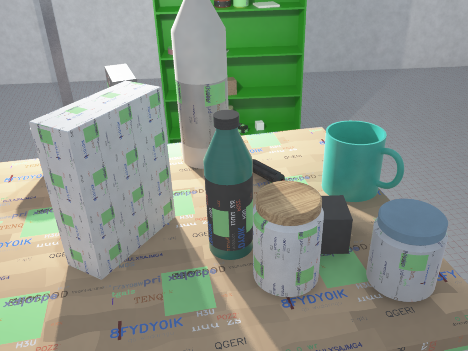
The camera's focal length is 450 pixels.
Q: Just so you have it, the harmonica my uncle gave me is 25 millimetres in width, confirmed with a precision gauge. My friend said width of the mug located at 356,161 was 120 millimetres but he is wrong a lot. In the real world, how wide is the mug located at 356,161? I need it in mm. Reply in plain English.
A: The mug located at 356,161: about 117 millimetres.
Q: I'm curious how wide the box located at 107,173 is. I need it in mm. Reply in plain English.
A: I'd put it at 164 millimetres.
